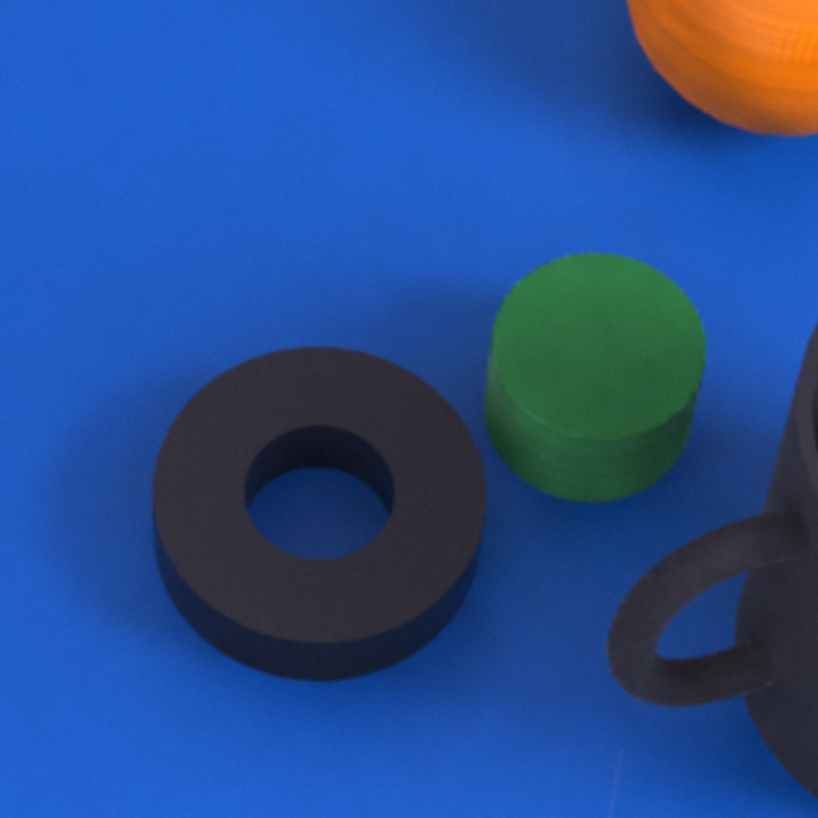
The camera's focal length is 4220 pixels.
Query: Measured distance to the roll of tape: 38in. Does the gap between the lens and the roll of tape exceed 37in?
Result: yes
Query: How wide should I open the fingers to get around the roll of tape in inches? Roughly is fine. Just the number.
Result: 3
